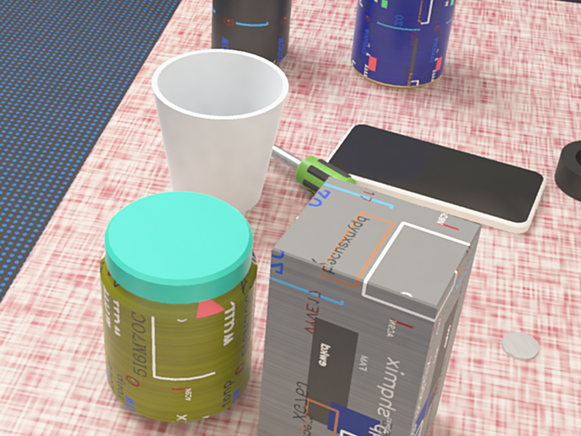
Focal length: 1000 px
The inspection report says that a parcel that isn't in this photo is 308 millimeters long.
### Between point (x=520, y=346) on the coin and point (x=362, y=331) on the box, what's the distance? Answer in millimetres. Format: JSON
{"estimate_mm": 171}

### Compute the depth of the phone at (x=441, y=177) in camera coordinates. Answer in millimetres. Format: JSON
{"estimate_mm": 679}

